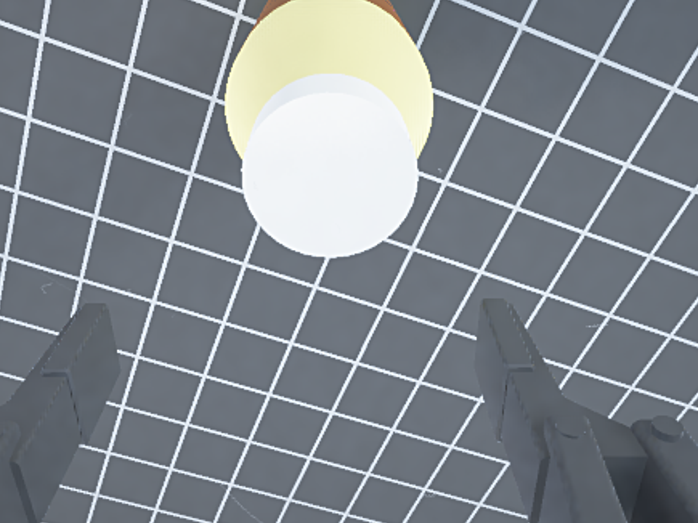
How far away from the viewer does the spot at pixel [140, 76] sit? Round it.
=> 24 cm
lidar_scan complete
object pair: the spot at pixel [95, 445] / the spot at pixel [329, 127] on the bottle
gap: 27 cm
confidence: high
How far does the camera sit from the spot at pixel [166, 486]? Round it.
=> 34 cm
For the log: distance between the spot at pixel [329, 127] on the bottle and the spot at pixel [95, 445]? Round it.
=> 27 cm
